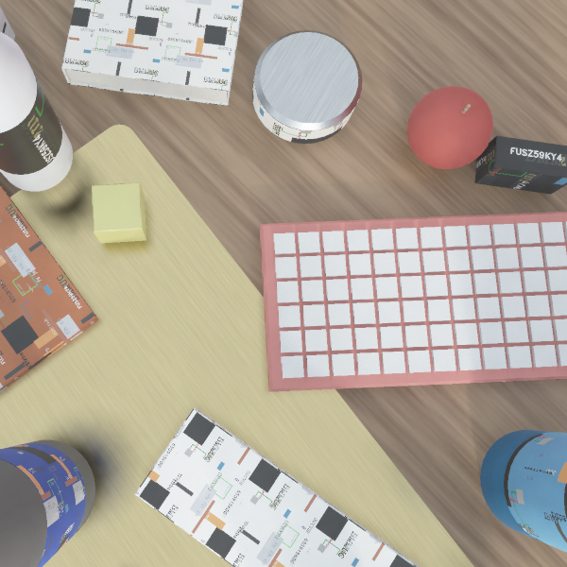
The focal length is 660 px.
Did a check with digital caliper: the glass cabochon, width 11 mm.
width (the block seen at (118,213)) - 39 mm
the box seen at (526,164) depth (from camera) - 497 mm
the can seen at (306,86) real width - 84 mm
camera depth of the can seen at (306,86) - 511 mm
